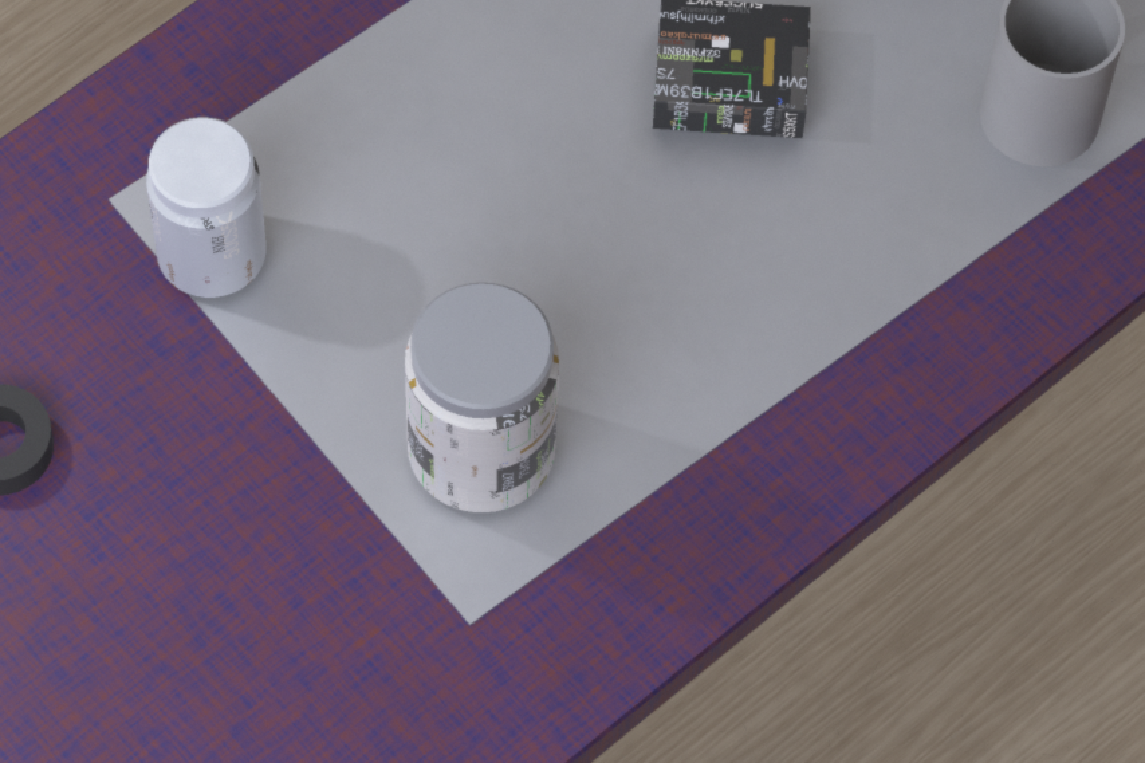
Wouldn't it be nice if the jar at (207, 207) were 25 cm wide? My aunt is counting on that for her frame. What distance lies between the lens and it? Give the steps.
Real size: about 6.0 cm
Endpoints: (152, 215), (261, 199)
Apparent size = sqrt((261 - 152)^2 + (215 - 199)^2) = 110 px
Focal length: about 3930 px
Depth = focal length * real size / apparent size = 3930 * 6.0 / 110 = 214.4 cm
